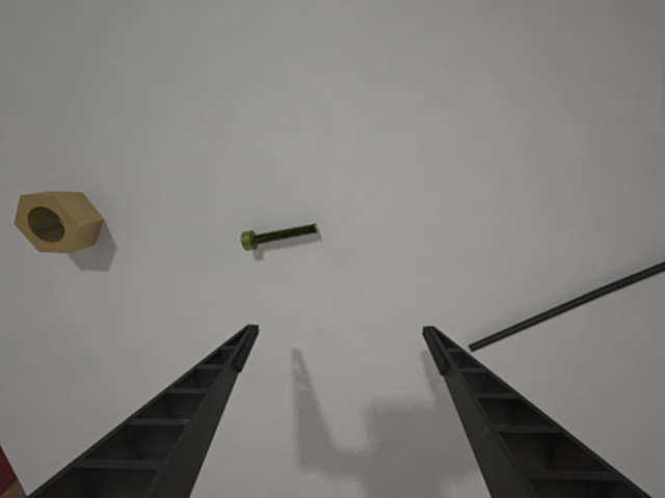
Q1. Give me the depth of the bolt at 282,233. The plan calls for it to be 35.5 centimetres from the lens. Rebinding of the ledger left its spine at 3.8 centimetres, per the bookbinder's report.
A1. It's 15.8 centimetres away.

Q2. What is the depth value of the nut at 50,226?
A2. That's 16.4 centimetres.

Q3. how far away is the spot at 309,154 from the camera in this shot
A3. That's 15.1 centimetres.

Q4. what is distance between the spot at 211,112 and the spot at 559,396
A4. Straight line: 28.3 centimetres.

